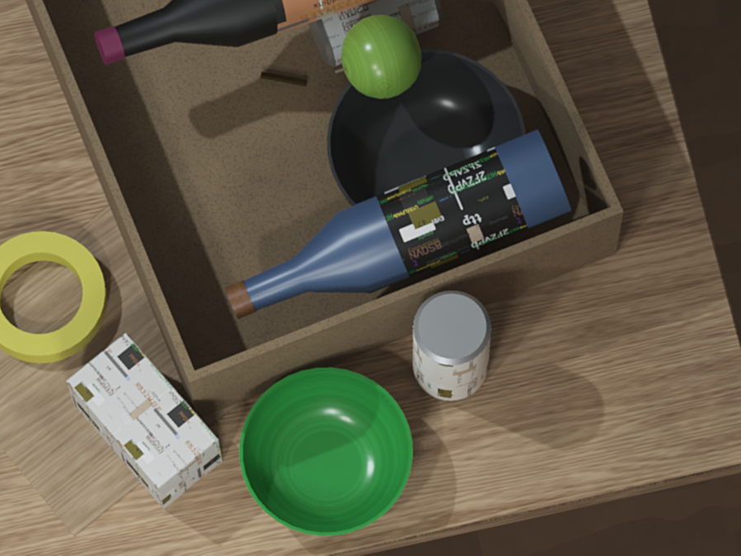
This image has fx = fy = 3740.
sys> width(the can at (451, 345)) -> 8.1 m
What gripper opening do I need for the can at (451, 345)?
About 0.06 m, going by the photo. Is 8.1 m a typo?
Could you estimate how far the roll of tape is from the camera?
3.32 m
